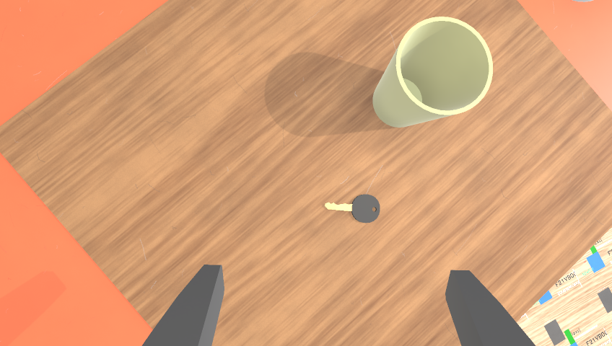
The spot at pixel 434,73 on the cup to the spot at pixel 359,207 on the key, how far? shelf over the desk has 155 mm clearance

approximately 129 mm

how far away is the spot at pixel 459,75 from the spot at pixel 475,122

approximately 84 mm

